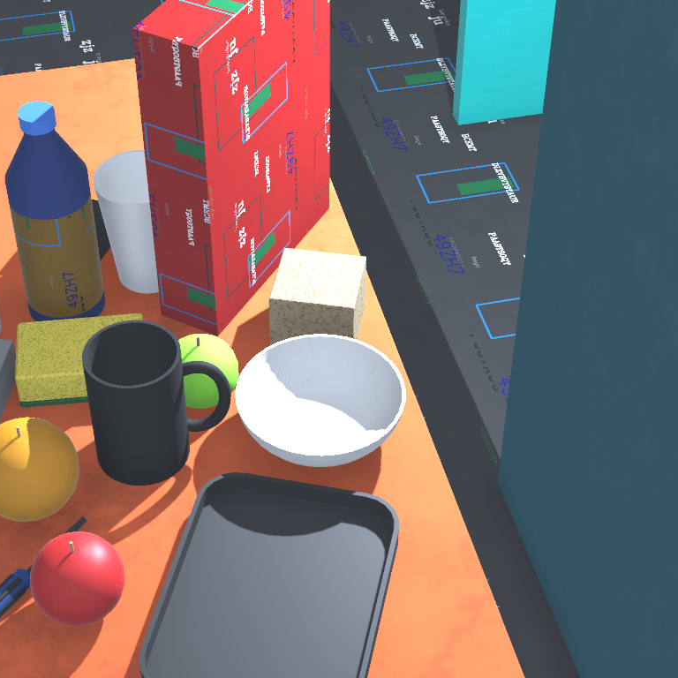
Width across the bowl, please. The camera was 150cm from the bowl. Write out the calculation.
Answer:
Depth = 150.0 cm (as stated)
Edge pixels: (236, 400), (404, 400)
Size in the image = 404 - 236 = 168 px
Focal length ≈ 1480 px
Real size = depth * size in the image / focal length = 150.0 * 168 / 1480 = 17.0 cm
